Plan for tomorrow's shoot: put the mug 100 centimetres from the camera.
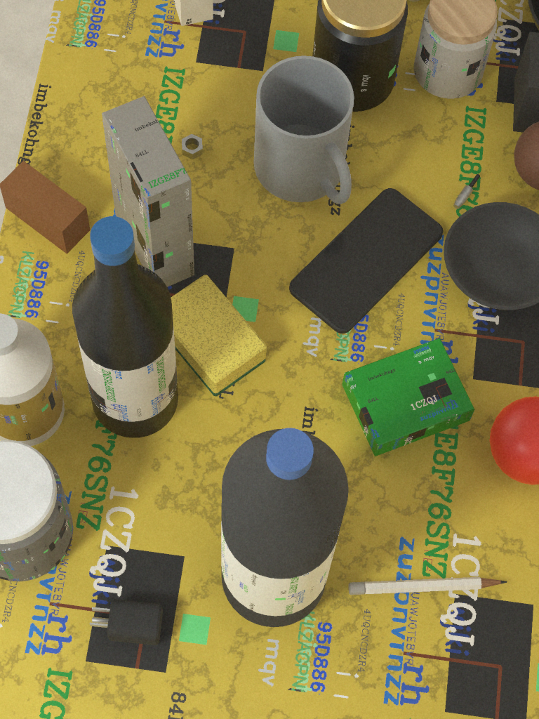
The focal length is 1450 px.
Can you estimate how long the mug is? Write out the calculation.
Distance ≈ 132.6 cm
Edge pixels: (301, 201), (305, 56)
Apparent size = √((305 − 301)² + (201 − 56)²) = 145 px
Real size = distance × apparent size ÷ focal length = 132.6 × 145 ÷ 1450 = 13.3 cm
